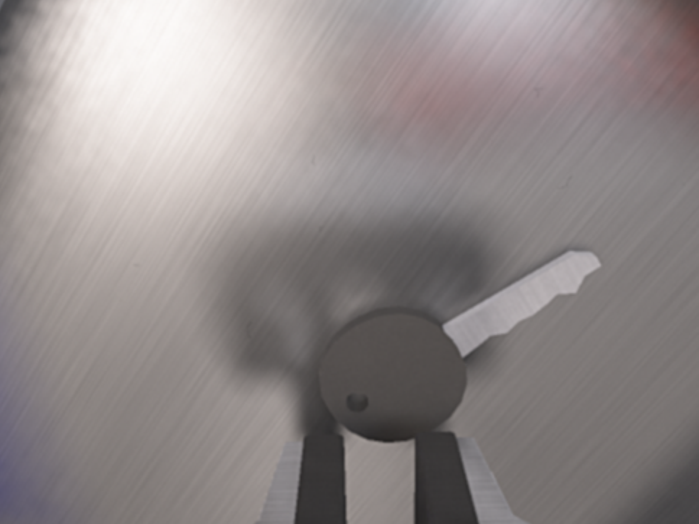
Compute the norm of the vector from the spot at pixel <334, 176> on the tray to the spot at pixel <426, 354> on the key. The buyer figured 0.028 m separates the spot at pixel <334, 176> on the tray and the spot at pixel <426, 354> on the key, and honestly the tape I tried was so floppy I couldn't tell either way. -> Approximately 0.033 m.
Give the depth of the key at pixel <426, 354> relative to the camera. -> Approximately 0.113 m.
